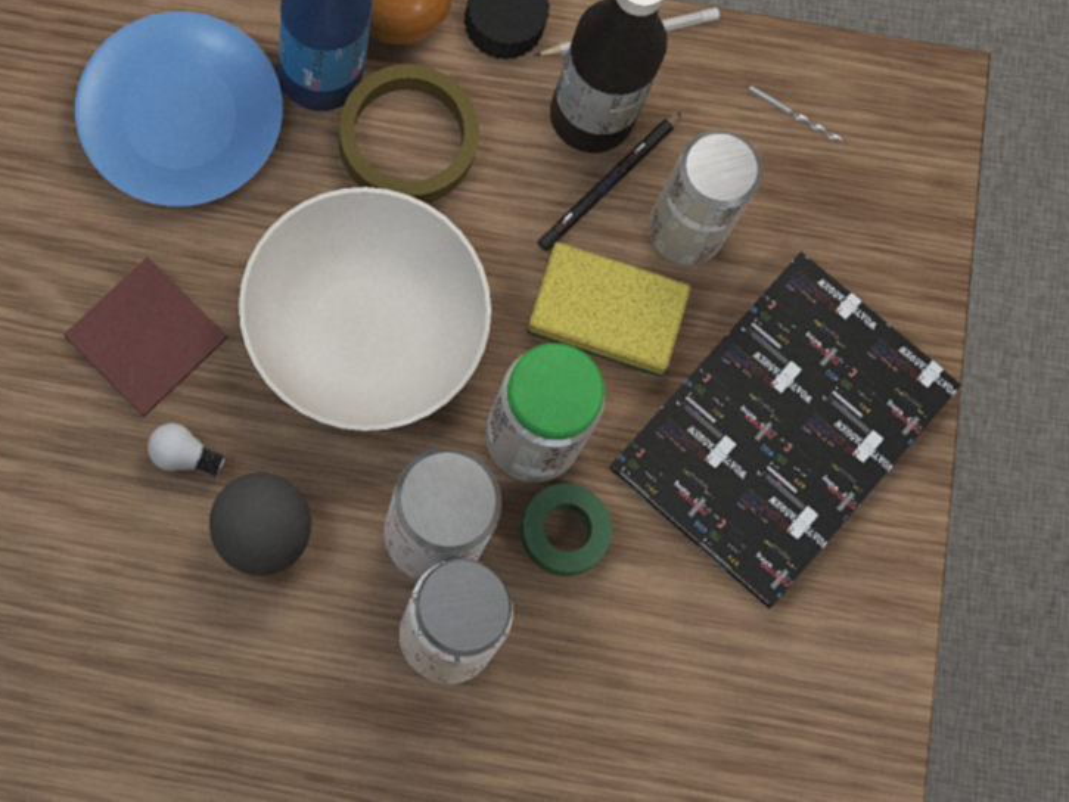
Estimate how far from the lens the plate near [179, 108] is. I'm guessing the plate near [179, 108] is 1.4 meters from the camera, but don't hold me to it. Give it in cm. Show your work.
Actual size ≈ 14.2 cm
Edges: (75, 109), (280, 109)
Apparent size = 280 - 75 = 205 px
Focal length ≈ 2390 px
Distance = focal length × actual size / apparent size = 2390 × 14.2 / 205 = 165.6 cm
